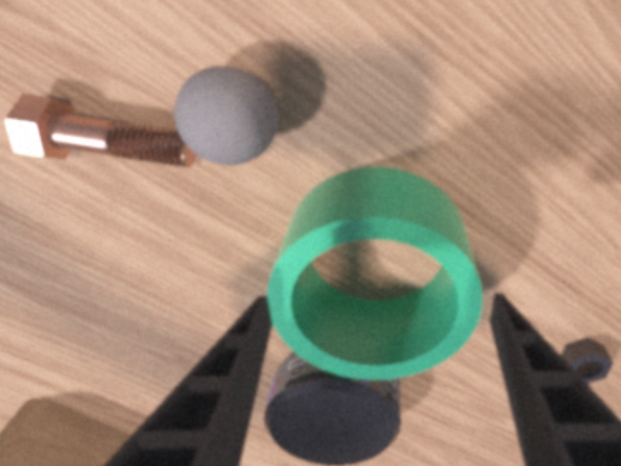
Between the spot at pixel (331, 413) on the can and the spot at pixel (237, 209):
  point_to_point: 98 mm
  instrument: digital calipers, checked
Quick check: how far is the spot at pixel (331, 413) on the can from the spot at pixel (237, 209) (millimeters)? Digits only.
98

